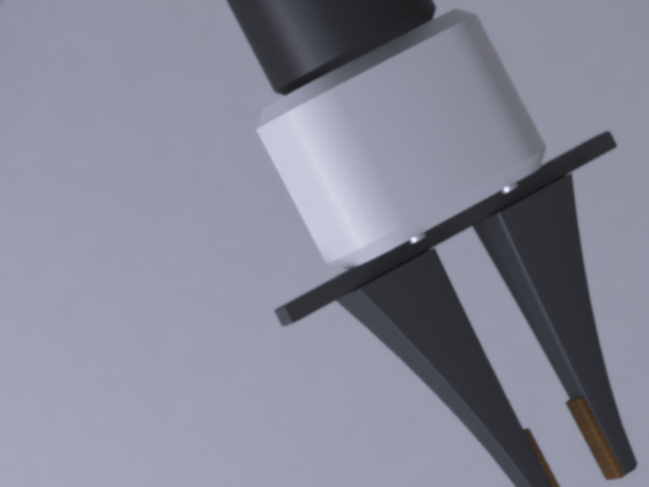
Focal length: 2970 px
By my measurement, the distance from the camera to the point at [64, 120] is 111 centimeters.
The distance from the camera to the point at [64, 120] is 111 centimeters.
